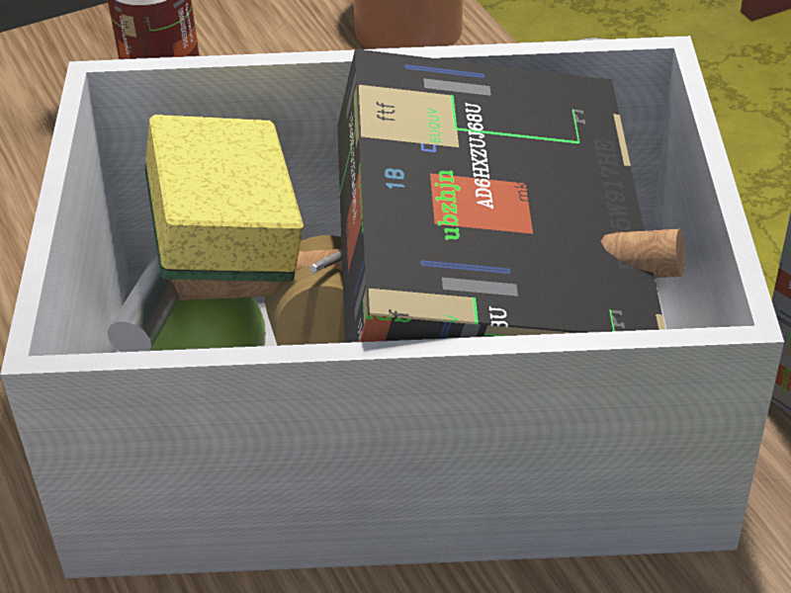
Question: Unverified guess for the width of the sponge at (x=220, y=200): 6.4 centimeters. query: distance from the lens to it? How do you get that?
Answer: Real span ≈ 8.6 cm
Opposite edges: (150, 197), (295, 199)
Span in pixels = sqrt((295 - 150)^2 + (199 - 197)^2) = 145 px
Focal length ≈ 1460 px
Distance = focal length * real span / span in pixels = 1460 * 8.6 / 145 = 86.6 cm
